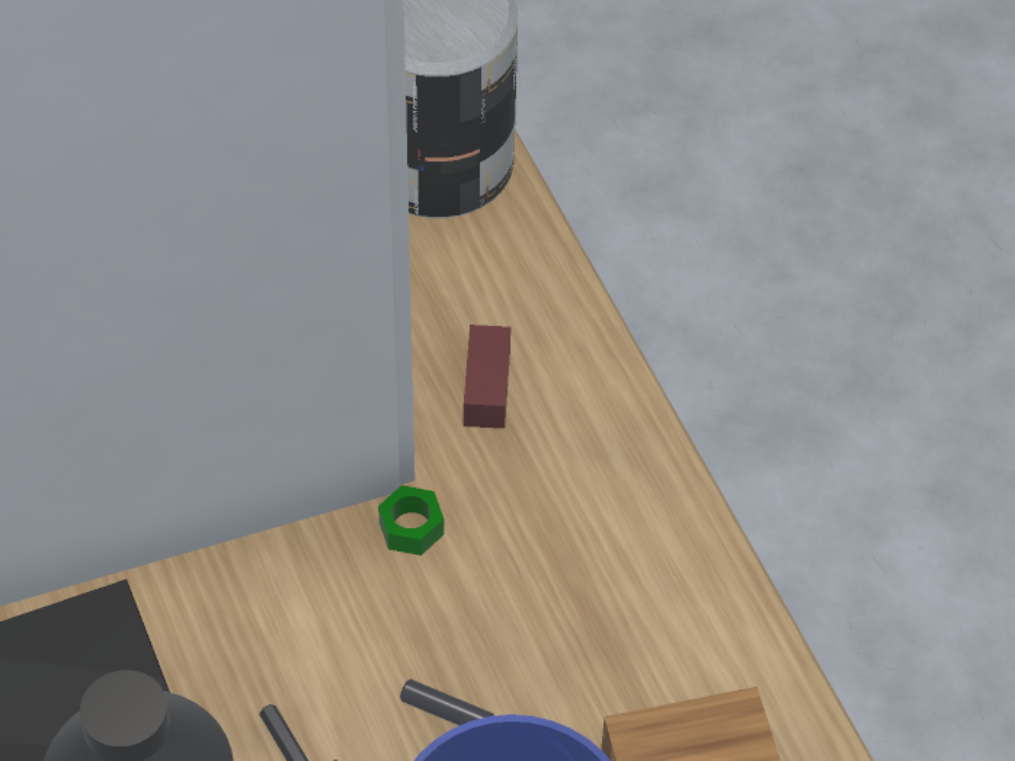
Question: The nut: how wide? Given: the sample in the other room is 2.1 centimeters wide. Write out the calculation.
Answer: Depth ≈ 113.6 cm
Opposite edges: (378, 520), (442, 520)
Size in the image = 442 - 378 = 64 px
Focal length ≈ 2600 px
Actual size = depth · size in the image / focal length = 113.6 · 64 / 2600 = 2.8 cm
